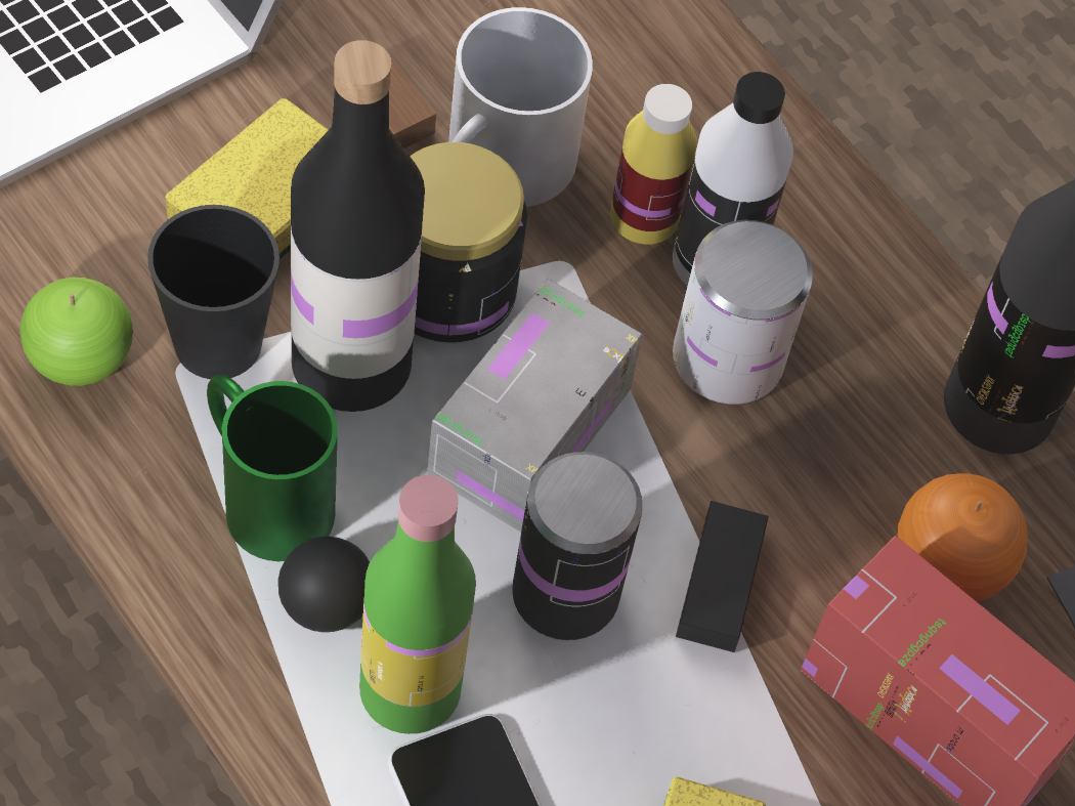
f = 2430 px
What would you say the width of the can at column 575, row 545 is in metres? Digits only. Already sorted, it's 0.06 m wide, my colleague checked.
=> 0.06
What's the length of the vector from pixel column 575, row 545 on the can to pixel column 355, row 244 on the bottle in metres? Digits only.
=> 0.2
